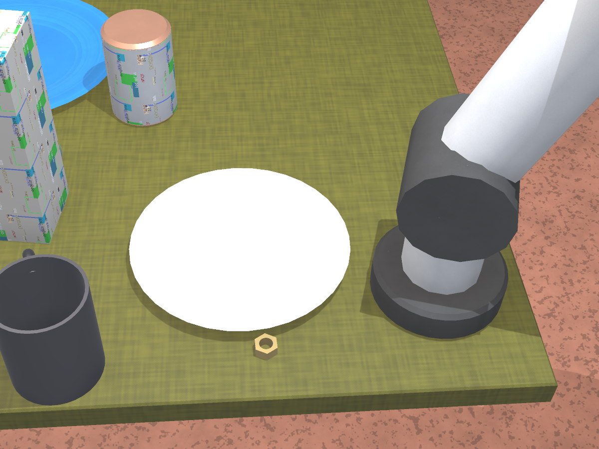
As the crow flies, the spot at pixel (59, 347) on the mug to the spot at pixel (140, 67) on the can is 0.355 m.
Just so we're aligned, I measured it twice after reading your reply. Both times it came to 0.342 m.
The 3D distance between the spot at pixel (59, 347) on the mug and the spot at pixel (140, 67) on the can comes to 0.342 m.
